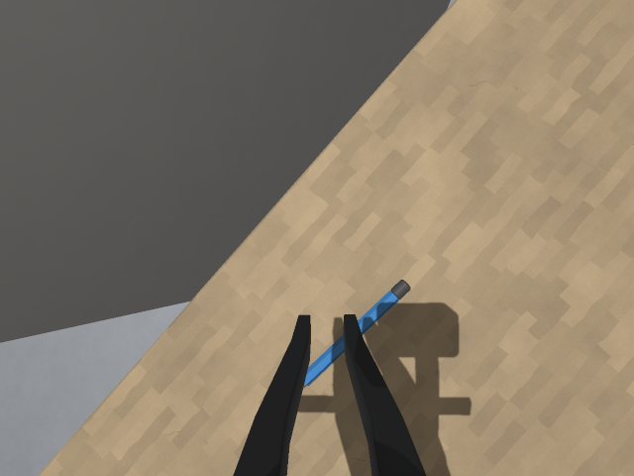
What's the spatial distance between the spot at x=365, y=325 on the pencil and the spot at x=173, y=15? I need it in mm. 327
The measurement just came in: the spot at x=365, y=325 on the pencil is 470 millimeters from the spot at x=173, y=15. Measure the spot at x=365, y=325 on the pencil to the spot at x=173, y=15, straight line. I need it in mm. 470
